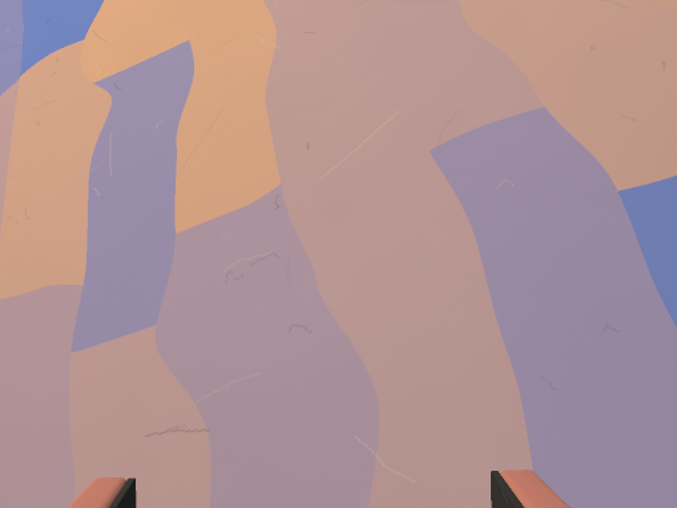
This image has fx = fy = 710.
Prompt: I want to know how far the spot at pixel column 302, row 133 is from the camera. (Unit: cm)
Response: Approx. 28.8 cm

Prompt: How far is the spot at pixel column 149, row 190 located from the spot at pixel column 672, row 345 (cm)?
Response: Approx. 20.8 cm

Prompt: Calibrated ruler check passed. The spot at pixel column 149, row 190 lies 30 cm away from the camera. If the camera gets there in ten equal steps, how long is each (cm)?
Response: 3 cm

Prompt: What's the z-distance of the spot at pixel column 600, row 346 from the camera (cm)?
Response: Approx. 20.3 cm

